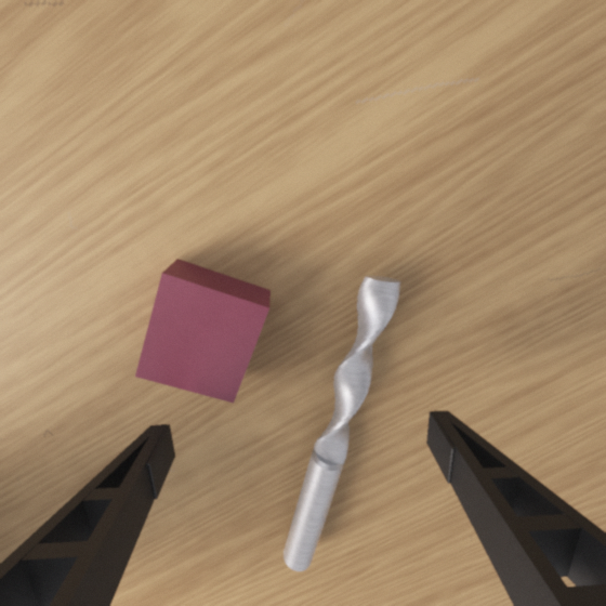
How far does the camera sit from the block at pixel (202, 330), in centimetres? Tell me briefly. Somewhere near 9.6cm.
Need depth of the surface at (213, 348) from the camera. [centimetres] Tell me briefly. Maybe 9.8cm.
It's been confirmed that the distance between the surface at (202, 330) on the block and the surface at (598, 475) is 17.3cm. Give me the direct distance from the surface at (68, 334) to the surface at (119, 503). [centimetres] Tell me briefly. Straight line: 6cm.
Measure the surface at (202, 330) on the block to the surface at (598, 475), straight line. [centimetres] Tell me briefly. It's 17.3cm, as stated.
